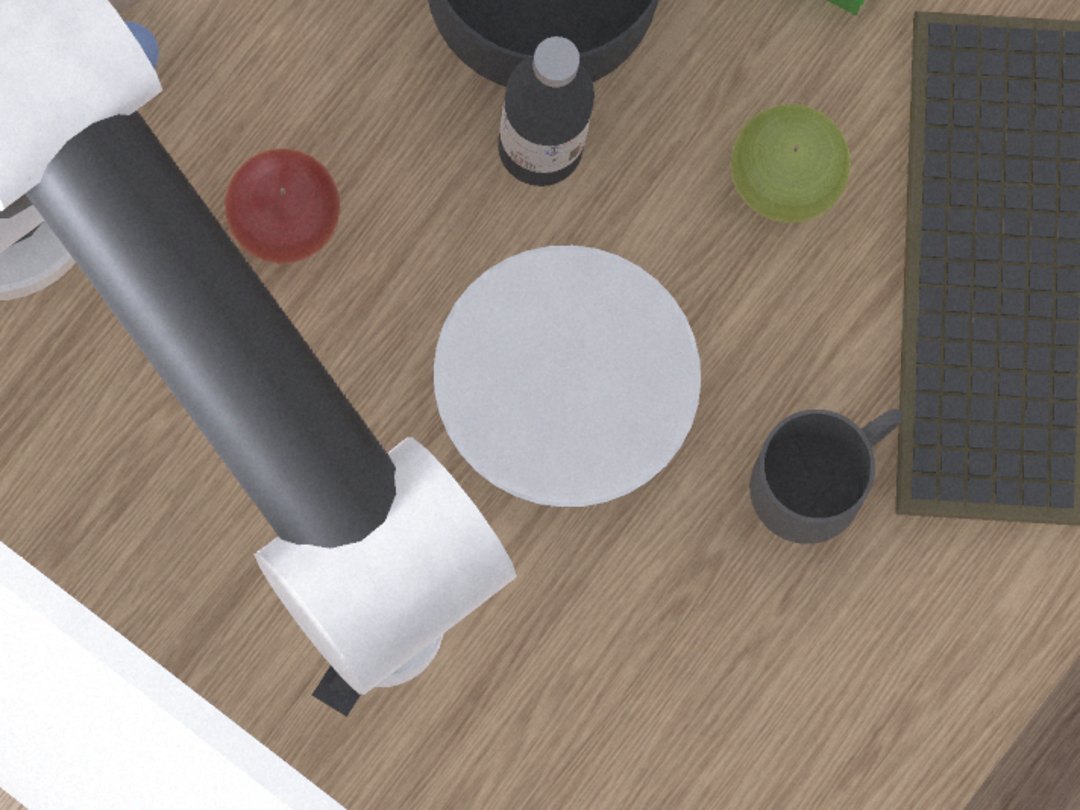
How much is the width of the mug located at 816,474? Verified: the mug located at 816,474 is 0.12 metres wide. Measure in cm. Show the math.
Actual span = 12.0 cm (given)
No estimate is needed, so the answer is 12.0 cm.
